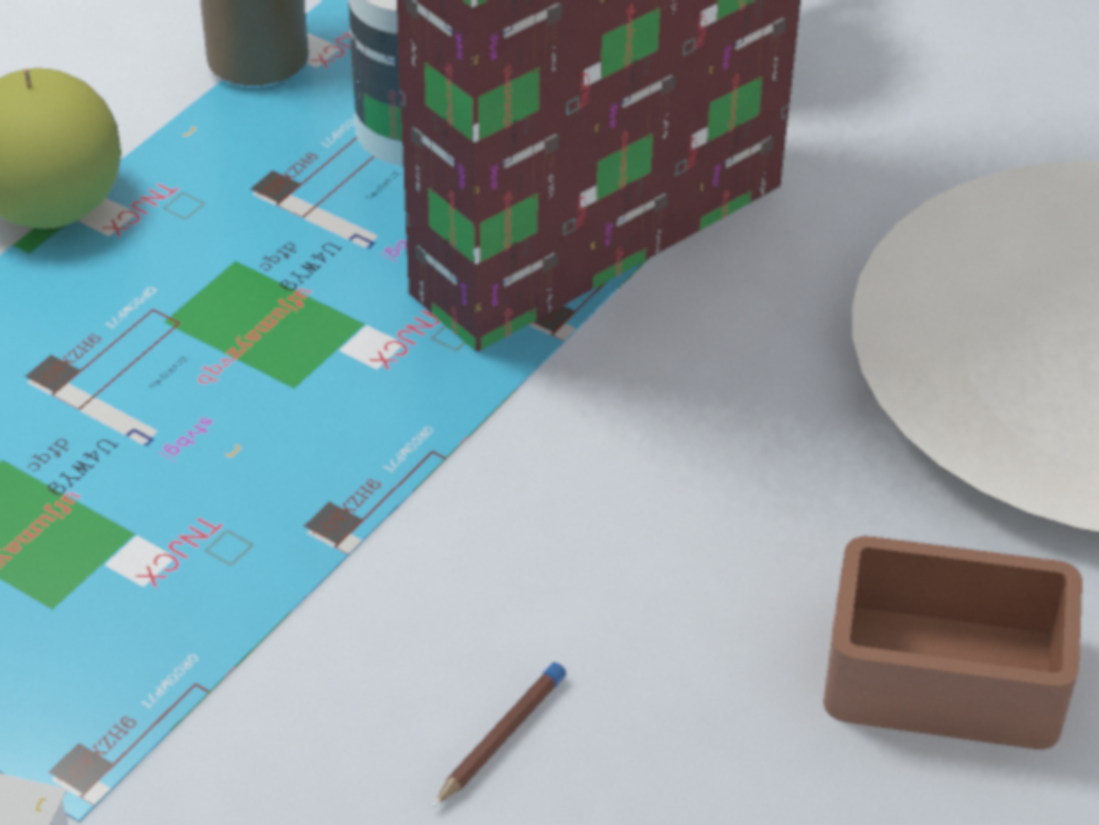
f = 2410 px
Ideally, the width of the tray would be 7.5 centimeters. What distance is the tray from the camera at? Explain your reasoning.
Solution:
Real size ≈ 9.4 cm
Edge pixels: (832, 626), (1077, 658)
Size in the image = √((1077 − 832)² + (658 − 626)²) = 247 px
Distance = focal length × real size ÷ size in the image = 2410 × 9.4 ÷ 247 = 91.7 cm
